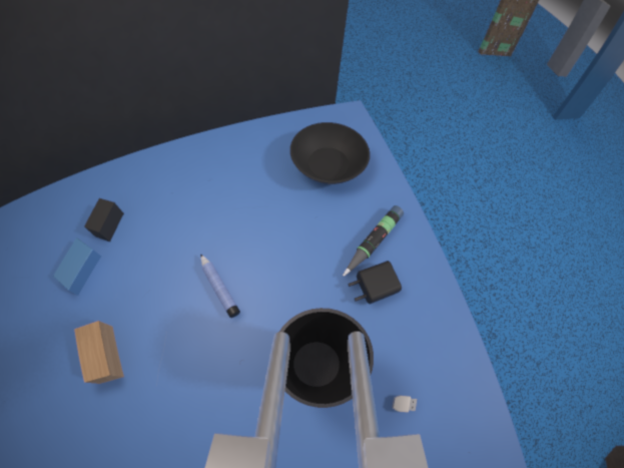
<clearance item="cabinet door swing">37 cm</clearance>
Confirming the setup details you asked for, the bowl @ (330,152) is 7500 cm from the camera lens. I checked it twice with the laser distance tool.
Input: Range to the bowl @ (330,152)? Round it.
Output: It looks closer to 47 cm, so I'd double-check that 7500 cm.
